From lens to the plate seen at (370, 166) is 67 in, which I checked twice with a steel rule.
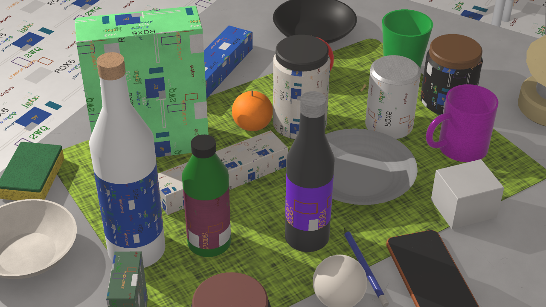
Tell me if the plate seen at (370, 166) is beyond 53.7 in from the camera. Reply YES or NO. YES
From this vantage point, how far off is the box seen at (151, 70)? around 62.7 in
